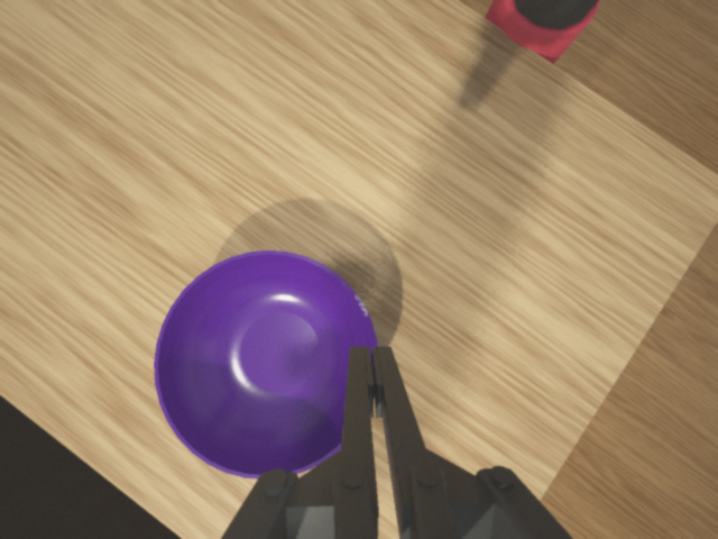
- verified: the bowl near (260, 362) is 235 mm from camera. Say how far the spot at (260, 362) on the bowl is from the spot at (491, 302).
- 176 mm.
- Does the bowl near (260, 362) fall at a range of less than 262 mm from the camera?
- Yes.
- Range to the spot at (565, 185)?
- 252 mm.
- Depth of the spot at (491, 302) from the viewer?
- 244 mm.
